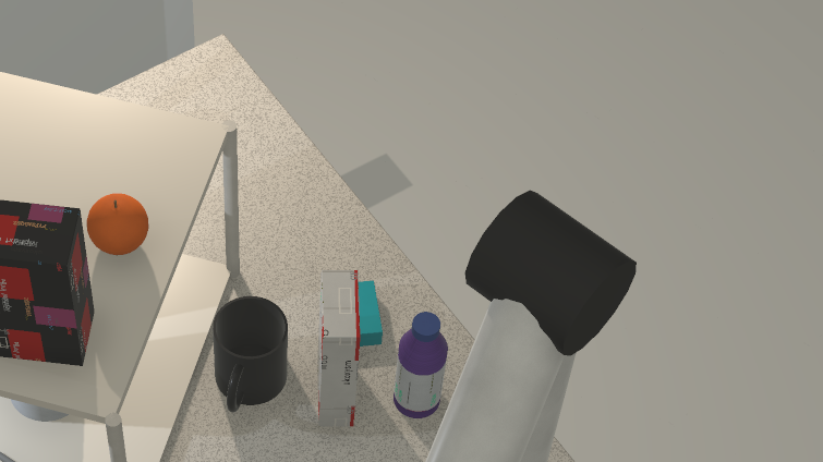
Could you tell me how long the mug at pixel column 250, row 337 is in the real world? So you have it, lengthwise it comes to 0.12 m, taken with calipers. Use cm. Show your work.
True span ≈ 12.0 cm (as stated)
So the length is 12.0 cm.
